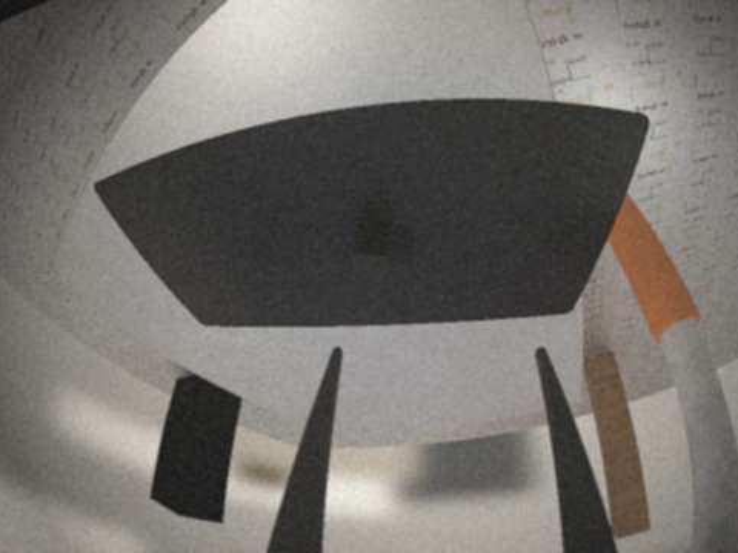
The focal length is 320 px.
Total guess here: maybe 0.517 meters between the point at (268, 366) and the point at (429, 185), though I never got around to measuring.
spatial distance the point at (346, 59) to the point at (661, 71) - 1.085 meters
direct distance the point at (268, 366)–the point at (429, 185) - 0.422 meters
